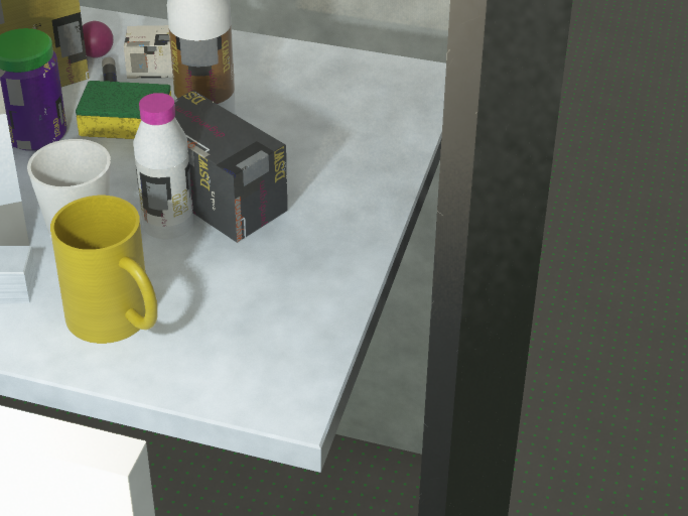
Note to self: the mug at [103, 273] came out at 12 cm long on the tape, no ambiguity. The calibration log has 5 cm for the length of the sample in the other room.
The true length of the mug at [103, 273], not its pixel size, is 12 cm.
